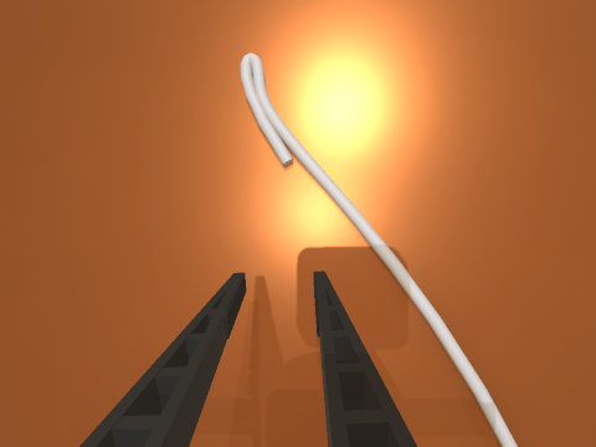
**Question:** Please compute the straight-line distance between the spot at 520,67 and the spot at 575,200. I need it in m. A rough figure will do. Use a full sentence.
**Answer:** The spot at 520,67 and the spot at 575,200 are 0.07 metres apart.

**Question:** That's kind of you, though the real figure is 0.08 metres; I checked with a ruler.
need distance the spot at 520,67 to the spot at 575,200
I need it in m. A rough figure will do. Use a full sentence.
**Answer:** Between the spot at 520,67 and the spot at 575,200, the distance is 0.08 metres.

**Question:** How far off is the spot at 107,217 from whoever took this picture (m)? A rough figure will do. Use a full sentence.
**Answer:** The range from the camera to the spot at 107,217 is 0.19 metres.

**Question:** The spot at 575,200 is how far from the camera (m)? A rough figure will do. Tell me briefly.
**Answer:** The spot at 575,200 sits 0.17 metres from the camera.

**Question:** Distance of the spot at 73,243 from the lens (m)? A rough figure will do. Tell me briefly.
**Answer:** The camera depth at the spot at 73,243 is 0.2 metres.

